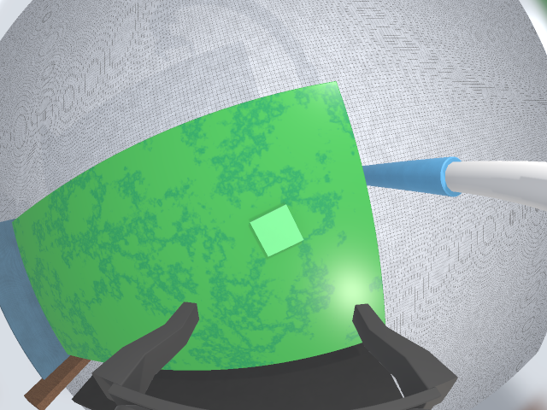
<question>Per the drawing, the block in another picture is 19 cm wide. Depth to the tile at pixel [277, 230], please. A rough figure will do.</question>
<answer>Approx. 42 cm.</answer>
